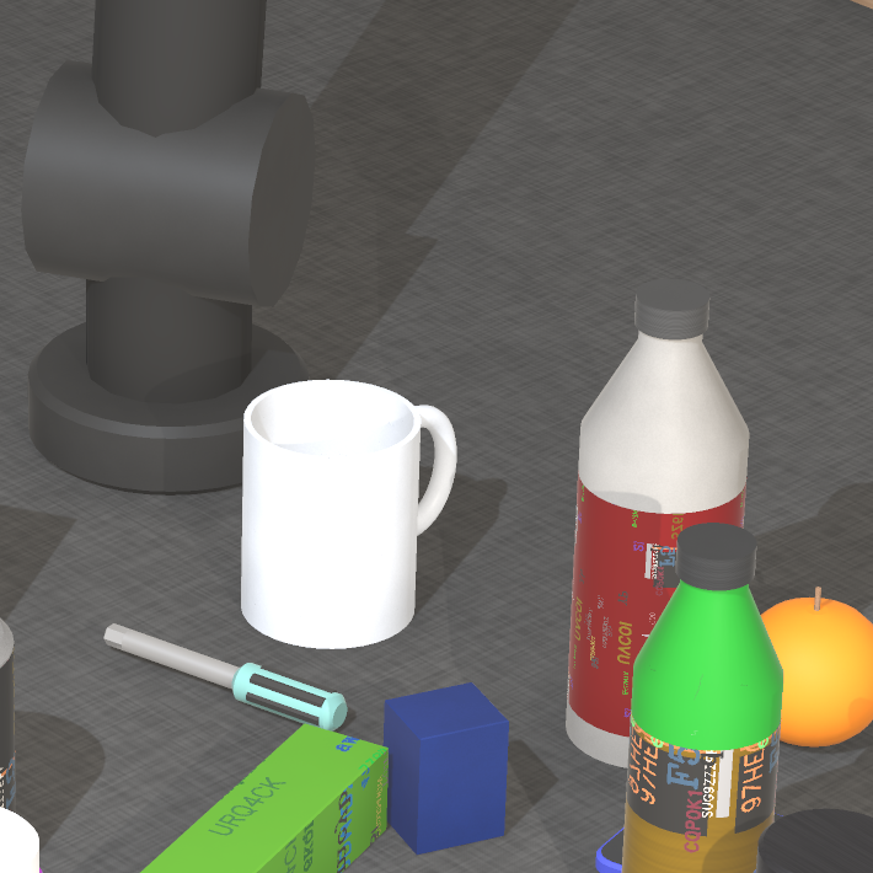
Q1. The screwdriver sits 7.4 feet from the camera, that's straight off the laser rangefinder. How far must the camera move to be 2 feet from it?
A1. 5.4 feet

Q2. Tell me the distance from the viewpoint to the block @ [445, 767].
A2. approx. 7 feet

